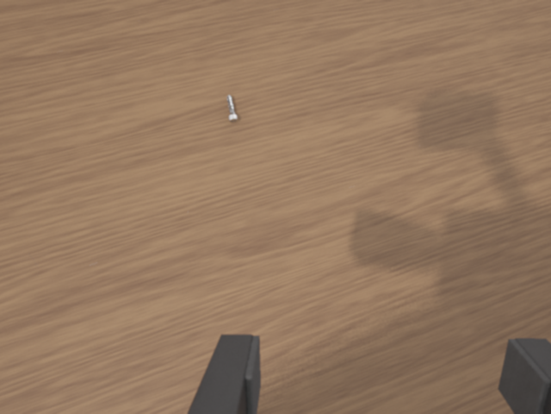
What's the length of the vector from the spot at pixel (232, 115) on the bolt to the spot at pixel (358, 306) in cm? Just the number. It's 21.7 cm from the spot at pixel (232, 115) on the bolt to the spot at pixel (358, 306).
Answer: 21.7
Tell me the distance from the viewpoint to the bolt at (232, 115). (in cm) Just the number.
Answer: 36.3
